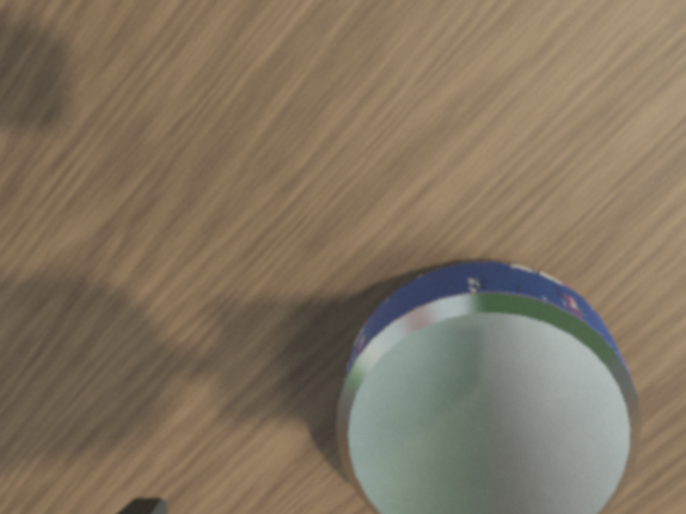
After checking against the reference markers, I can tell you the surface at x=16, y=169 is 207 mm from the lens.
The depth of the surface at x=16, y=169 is 207 mm.
